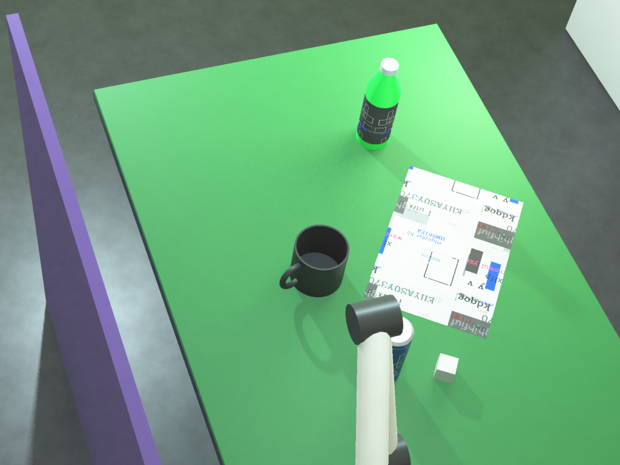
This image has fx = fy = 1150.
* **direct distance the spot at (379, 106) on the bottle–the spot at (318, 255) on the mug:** 0.9 feet
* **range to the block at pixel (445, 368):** 5.9 feet
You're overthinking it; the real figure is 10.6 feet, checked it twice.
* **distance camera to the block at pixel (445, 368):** 10.6 feet
